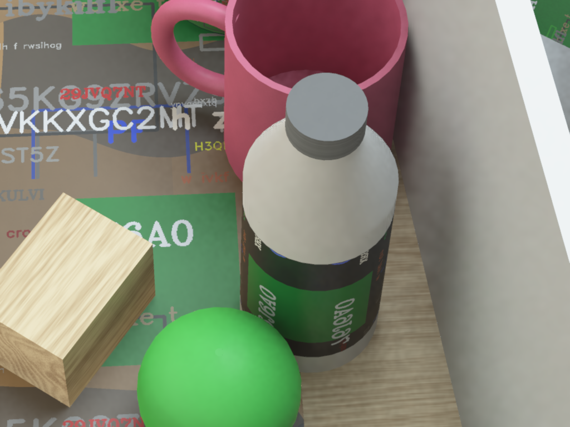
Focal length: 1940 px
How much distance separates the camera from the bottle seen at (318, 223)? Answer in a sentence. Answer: Its depth is about 730 millimetres.
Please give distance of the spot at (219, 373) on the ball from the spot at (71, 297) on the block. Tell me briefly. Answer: ~78 millimetres
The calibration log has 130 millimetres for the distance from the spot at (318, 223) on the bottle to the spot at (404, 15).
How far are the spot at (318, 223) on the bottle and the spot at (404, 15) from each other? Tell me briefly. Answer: 130 millimetres
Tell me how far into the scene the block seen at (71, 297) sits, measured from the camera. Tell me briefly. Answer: 801 millimetres from the camera.
